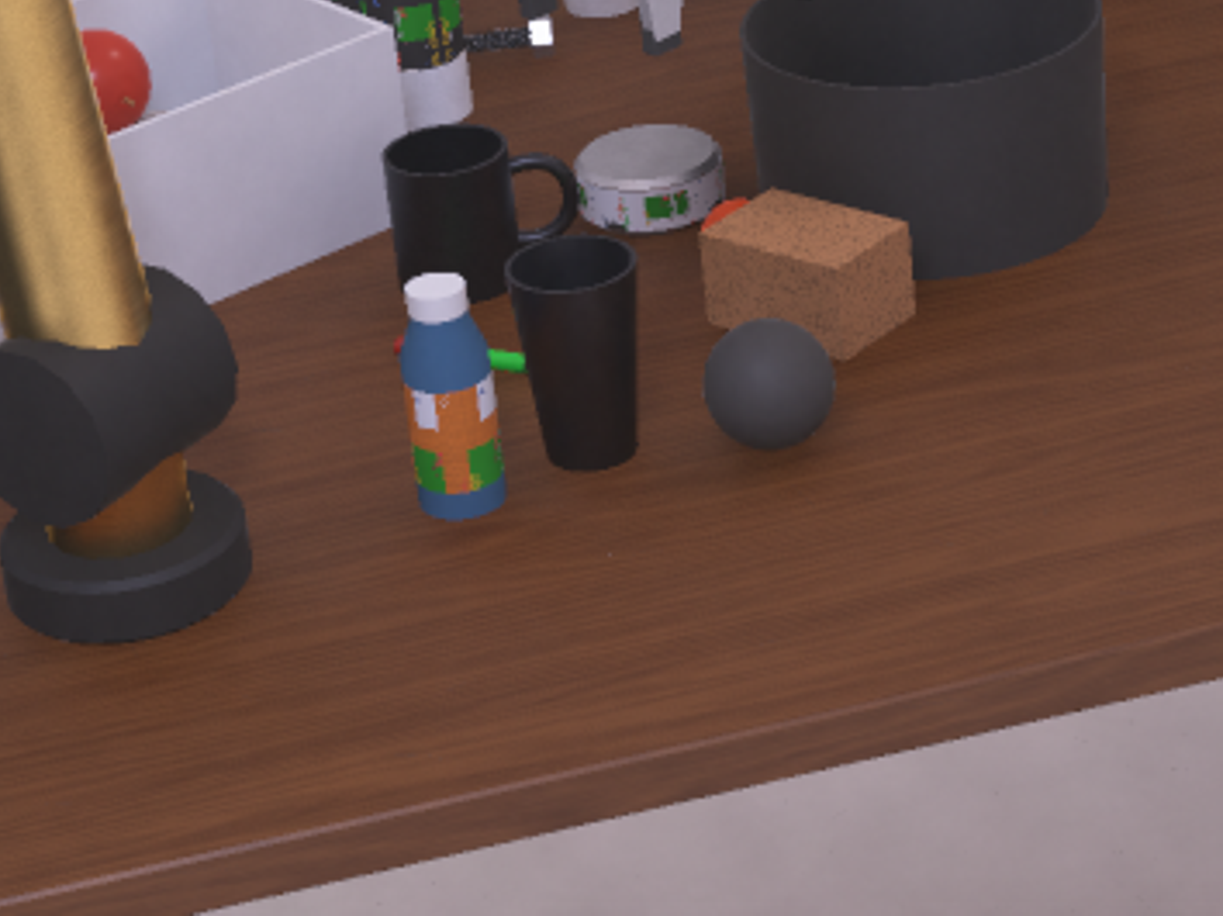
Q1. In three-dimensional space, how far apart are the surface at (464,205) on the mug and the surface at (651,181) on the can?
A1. Somewhere around 0.12m.

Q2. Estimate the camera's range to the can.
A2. About 2.3m from the camera.

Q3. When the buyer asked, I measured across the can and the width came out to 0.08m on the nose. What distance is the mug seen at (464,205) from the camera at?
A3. 2.18m.

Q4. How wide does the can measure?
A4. 0.08m

